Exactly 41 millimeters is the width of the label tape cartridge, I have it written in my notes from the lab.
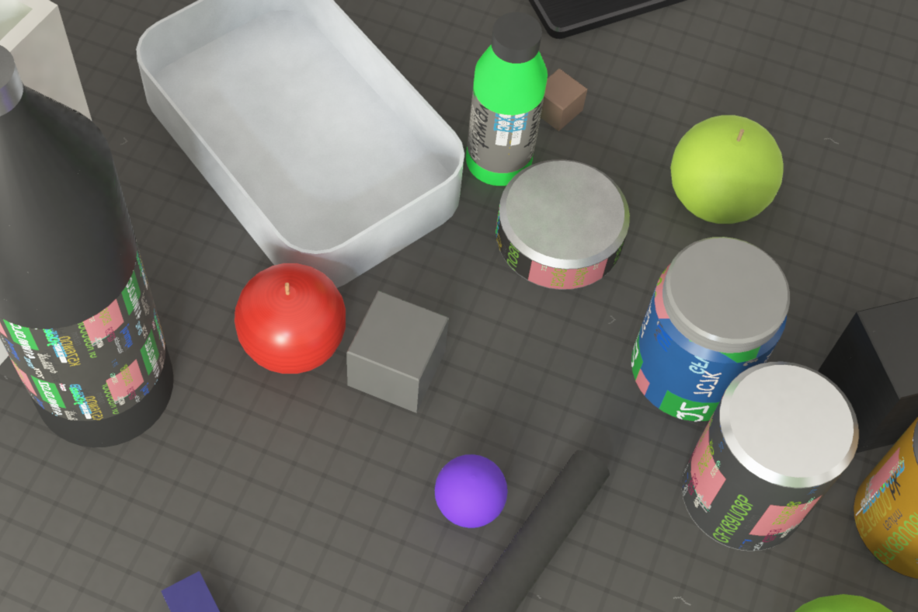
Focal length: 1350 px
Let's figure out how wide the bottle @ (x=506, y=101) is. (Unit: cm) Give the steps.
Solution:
Distance from the camera ≈ 85.7 cm
Edges: (472, 94), (542, 103)
Size in pixels = √((542 − 472)² + (103 − 94)²) = 71 px
Real size = distance from the camera × size in pixels / focal length = 85.7 × 71 / 1350 = 4.5 cm
